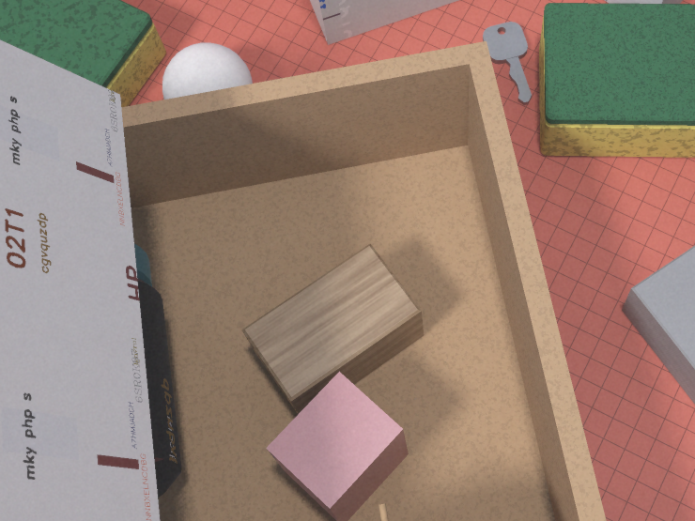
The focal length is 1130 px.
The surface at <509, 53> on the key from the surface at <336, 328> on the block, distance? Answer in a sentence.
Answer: A straight line from the surface at <509, 53> on the key to the surface at <336, 328> on the block would be 165 mm long.
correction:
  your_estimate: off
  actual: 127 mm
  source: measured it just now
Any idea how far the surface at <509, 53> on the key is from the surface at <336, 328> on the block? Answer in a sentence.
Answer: Going straight from the surface at <509, 53> on the key to the surface at <336, 328> on the block covers 127 mm.
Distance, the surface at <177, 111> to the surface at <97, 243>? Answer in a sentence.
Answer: The surface at <177, 111> and the surface at <97, 243> are 83 mm apart.
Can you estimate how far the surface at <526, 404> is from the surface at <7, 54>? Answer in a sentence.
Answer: In the real scene, the surface at <7, 54> and the surface at <526, 404> are separated by 187 mm, point to point.
